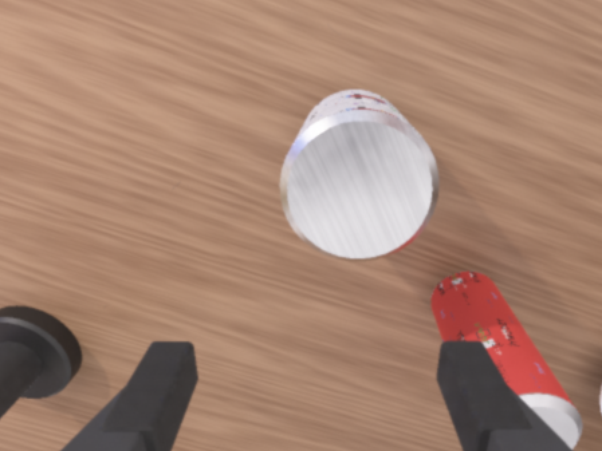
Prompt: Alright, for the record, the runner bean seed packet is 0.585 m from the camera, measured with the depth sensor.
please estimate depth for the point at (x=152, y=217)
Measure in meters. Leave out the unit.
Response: 0.326

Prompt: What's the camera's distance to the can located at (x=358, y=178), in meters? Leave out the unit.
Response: 0.185

